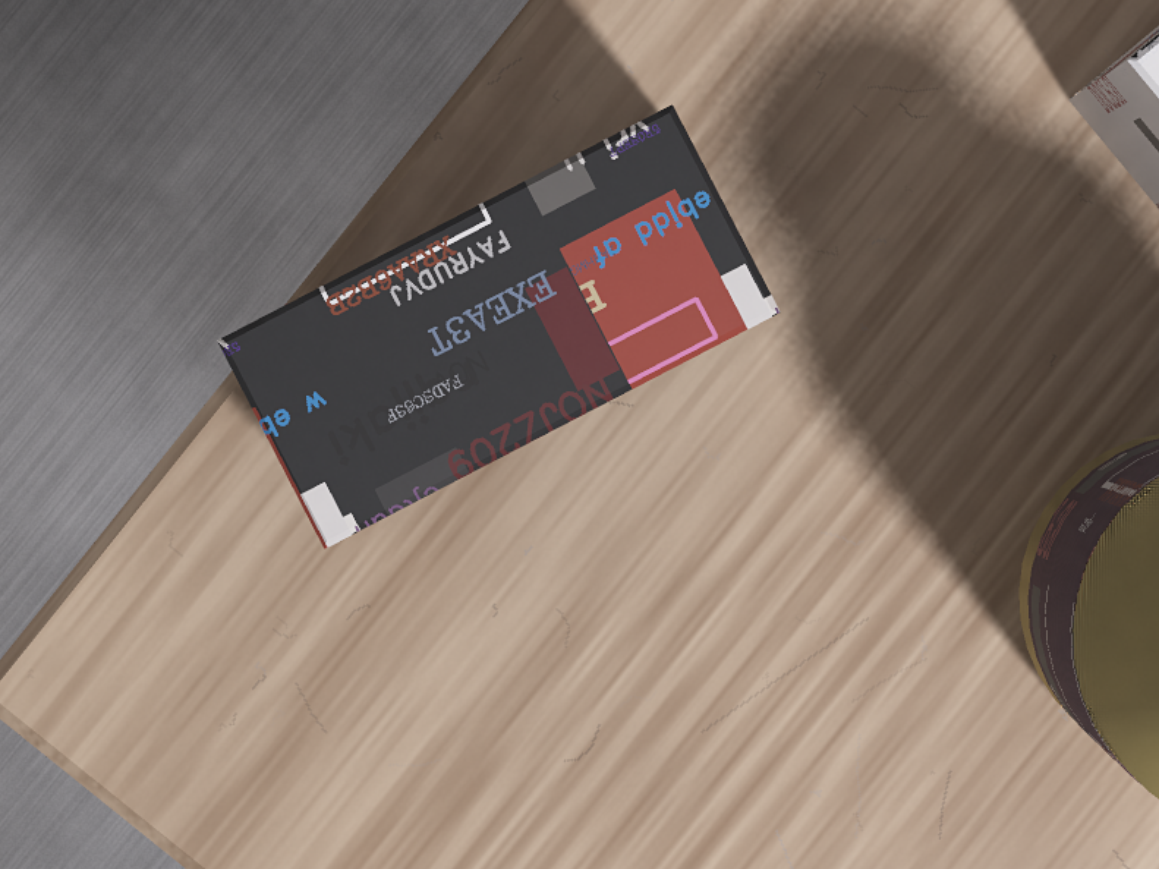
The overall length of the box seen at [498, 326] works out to 6.1 cm.
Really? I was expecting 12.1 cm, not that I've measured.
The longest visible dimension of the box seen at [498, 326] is 6.1 cm.
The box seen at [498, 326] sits 46.5 cm from the camera.
